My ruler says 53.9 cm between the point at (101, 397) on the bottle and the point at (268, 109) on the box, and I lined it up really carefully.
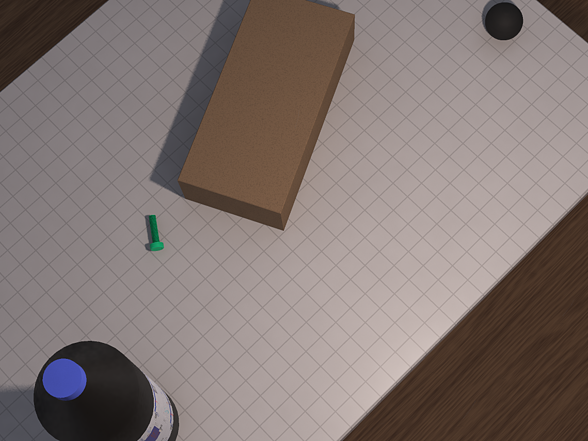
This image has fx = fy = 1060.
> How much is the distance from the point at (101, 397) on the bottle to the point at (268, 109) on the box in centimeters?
53.9 cm.
